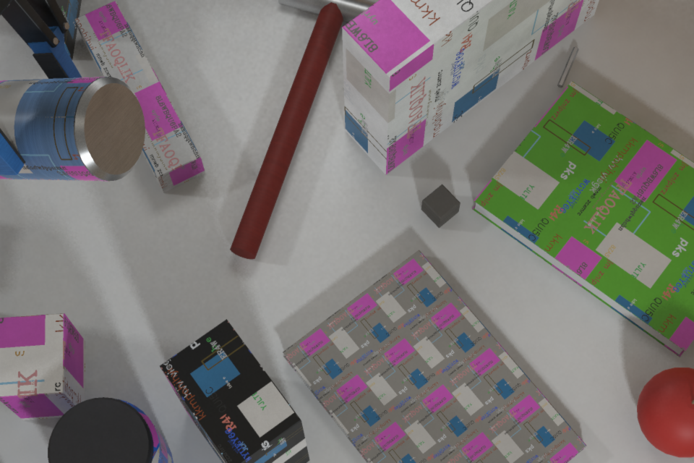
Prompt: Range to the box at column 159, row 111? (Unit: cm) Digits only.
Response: 116.8

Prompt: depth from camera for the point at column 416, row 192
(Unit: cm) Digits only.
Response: 117.6

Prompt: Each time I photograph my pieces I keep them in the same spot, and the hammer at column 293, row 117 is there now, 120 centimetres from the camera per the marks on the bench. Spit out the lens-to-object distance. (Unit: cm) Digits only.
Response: 120

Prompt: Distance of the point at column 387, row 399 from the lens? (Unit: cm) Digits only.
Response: 111.1

